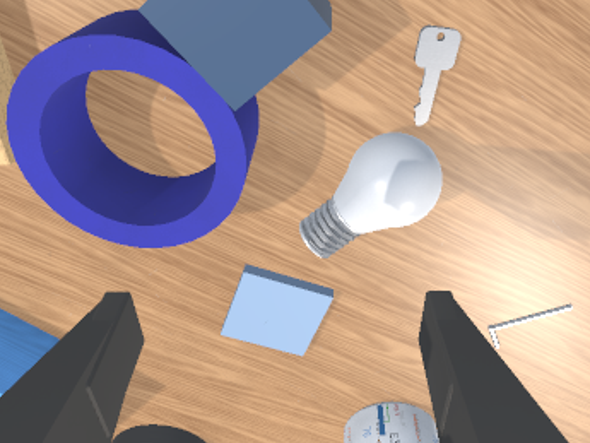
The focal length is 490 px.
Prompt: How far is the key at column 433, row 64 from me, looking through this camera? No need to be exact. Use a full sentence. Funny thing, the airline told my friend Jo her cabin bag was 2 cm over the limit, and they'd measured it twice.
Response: The scene depth at the key at column 433, row 64 is 23 cm.

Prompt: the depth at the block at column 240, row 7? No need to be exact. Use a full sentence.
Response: The distance from the camera to the block at column 240, row 7 is 18 cm.

